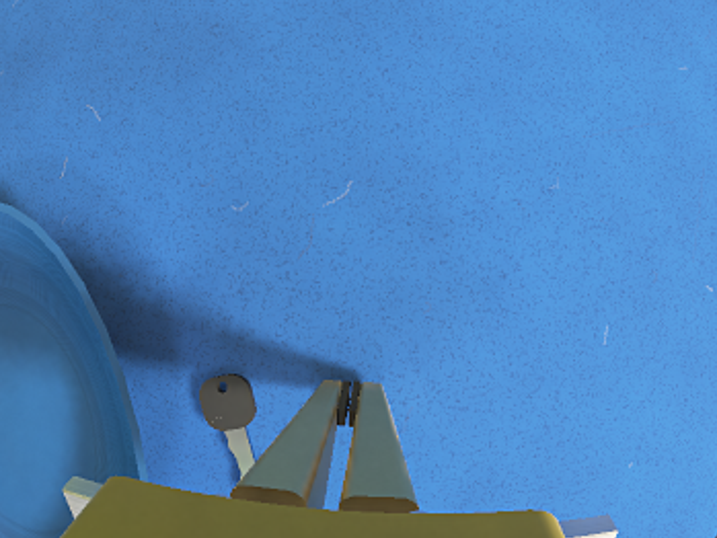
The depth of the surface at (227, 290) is 14.8 centimeters.
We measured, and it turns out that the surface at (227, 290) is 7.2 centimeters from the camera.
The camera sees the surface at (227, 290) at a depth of 7.2 centimeters.
